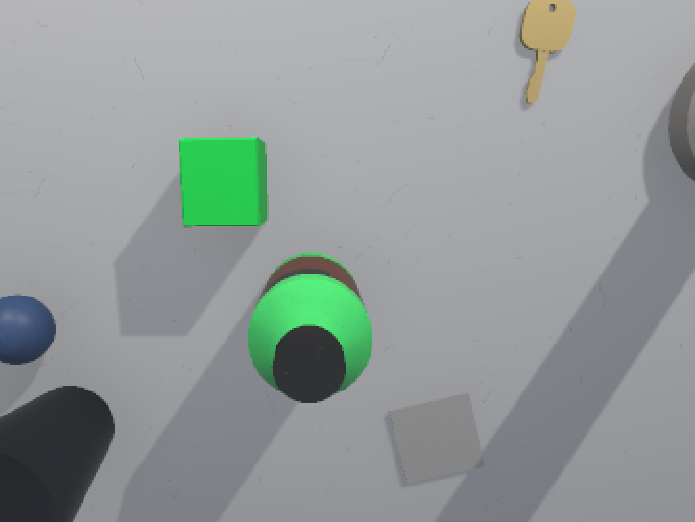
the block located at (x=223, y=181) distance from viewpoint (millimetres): 285
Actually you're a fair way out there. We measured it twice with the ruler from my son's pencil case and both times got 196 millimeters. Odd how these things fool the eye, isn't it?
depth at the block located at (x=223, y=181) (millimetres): 196
